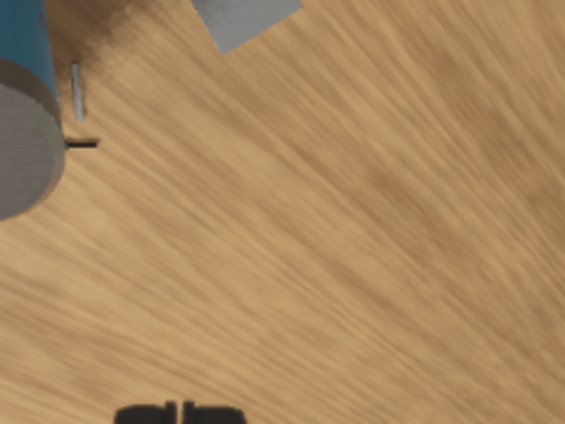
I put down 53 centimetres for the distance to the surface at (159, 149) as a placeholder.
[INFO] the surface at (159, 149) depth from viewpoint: 38.1 centimetres
